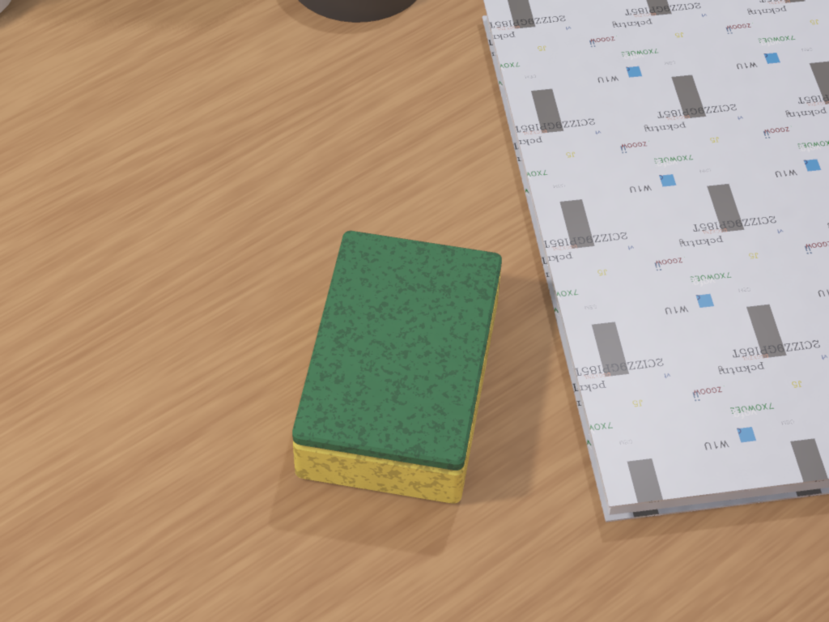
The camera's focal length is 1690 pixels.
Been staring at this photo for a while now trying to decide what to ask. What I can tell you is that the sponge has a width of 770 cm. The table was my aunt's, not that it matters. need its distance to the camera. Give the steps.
770 cm can't be right, so I'll go by the picture.
True size ≈ 5.9 cm
Edges: (313, 349), (482, 381)
Size in pixels = √((482 - 313)² + (381 - 349)²) = 172 px
Distance = focal length × true size / size in pixels = 1690 × 5.9 / 172 = 58.0 cm
